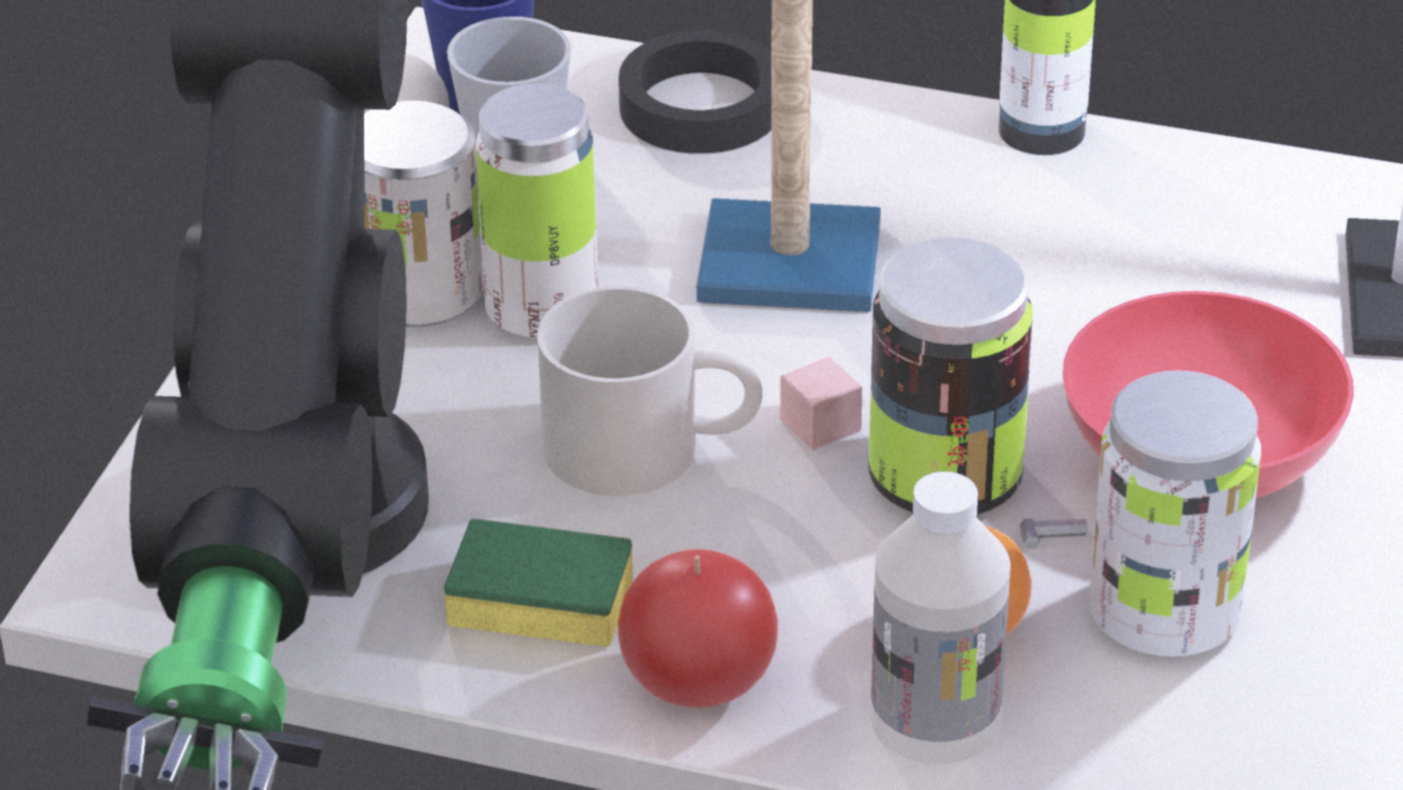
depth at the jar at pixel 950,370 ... 1.82 m
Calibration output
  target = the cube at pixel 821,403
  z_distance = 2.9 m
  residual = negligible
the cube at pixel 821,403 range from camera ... 2.9 m
